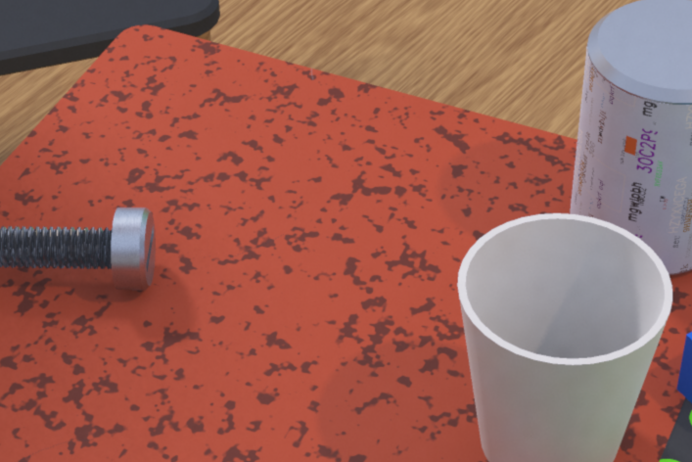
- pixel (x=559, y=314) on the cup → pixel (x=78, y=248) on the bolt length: 22.2 cm
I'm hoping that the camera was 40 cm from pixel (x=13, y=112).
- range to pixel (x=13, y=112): 237 cm
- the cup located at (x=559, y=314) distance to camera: 71.4 cm
